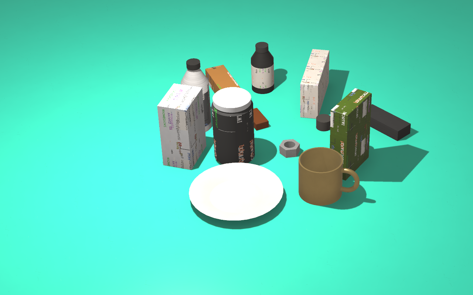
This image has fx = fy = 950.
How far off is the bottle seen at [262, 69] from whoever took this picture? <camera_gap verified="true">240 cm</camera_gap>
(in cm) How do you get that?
Distance from the camera ≈ 240.0 cm (from the question)
There's nothing to calculate: the depth is 240.0 cm.
